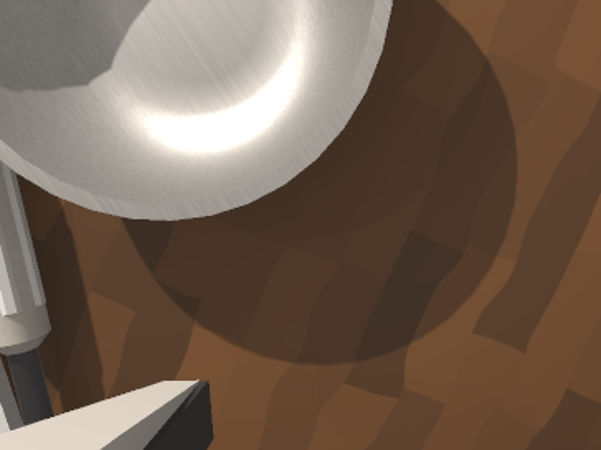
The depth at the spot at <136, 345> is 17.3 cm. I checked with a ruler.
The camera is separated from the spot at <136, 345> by 17.3 cm.
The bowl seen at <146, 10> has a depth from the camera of 15.1 cm.
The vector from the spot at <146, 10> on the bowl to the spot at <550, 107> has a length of 11.3 cm.
